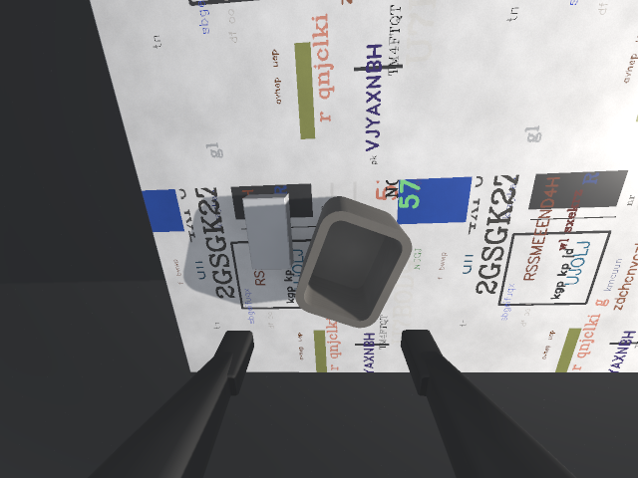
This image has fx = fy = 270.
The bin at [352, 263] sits 26.7 cm from the camera.
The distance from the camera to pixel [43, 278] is 115.1 cm.
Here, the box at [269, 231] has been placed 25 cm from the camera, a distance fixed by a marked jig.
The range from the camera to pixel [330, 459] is 151.7 cm.
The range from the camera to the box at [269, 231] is 25 cm.
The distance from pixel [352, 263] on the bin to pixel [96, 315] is 147.6 cm.
